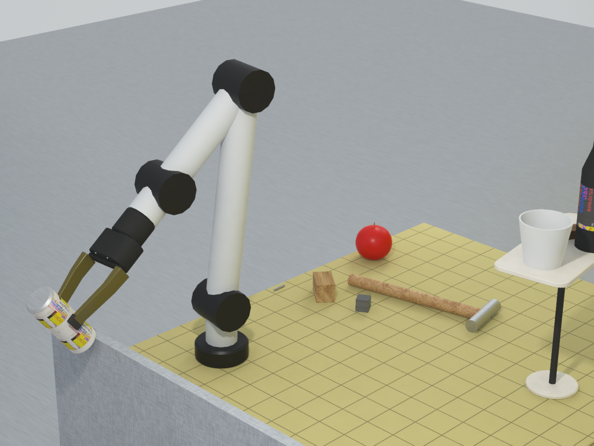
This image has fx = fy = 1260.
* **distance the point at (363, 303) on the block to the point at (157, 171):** 56 cm
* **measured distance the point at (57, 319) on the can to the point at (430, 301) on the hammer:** 81 cm
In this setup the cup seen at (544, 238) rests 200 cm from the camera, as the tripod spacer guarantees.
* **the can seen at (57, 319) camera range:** 205 cm
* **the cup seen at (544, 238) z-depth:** 200 cm
